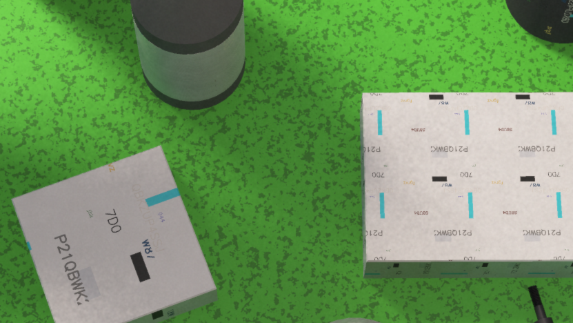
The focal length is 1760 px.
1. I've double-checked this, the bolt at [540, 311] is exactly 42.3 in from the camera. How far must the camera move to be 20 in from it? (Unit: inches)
22.3 in
